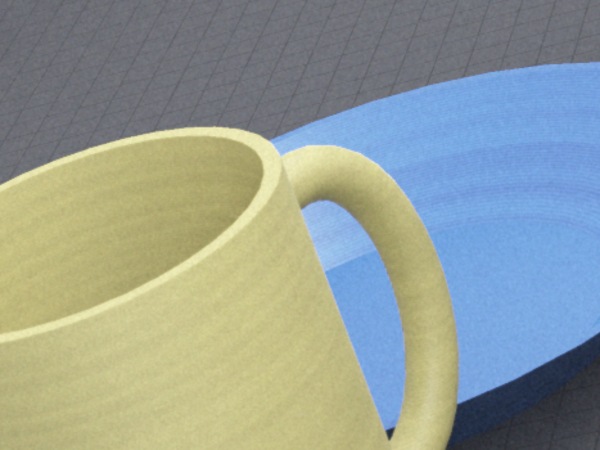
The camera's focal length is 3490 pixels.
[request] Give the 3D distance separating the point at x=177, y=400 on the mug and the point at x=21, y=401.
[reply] About 2.5 cm, straight-line.
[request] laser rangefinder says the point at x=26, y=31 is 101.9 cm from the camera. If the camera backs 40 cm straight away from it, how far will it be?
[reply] That comes to 141.9 cm.
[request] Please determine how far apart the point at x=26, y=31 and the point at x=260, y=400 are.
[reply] Straight line: 47.5 cm.
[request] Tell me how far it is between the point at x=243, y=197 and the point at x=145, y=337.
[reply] I get 5.8 cm.
